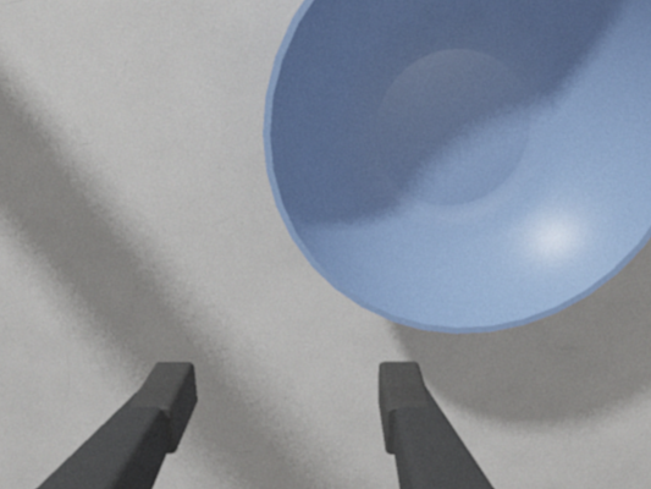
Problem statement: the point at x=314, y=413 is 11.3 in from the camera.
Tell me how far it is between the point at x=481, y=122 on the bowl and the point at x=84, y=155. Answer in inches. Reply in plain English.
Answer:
I get 7.8 in.
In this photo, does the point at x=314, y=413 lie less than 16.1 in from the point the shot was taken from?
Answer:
yes
